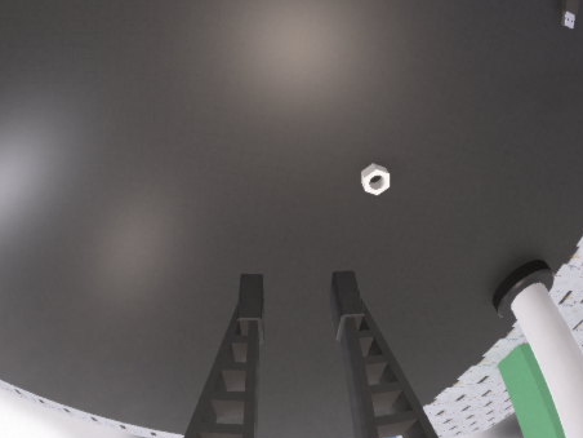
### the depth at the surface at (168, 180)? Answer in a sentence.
The distance between the lens and the surface at (168, 180) is 9.5 inches.

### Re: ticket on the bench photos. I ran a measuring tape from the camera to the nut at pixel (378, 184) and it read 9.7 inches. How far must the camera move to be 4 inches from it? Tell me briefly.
Going by the figure you gave, it's 5.7 inches.

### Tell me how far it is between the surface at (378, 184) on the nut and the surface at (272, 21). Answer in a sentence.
The 3D distance between the surface at (378, 184) on the nut and the surface at (272, 21) comes to 5.5 inches.

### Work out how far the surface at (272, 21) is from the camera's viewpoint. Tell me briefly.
The surface at (272, 21) is at a depth of 7 inches.

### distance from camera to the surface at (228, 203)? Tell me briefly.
The surface at (228, 203) is at a depth of 10 inches.

